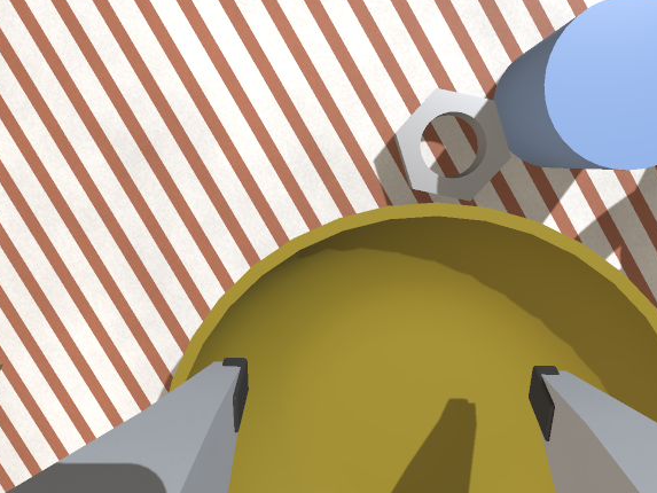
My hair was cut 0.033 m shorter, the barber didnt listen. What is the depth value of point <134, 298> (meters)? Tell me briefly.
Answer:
Roughly 0.194 metres.
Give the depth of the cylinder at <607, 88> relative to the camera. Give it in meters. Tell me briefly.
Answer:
Estimated at 0.128 metres.
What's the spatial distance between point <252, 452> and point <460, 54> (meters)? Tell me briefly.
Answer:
The distance is about 0.121 metres.
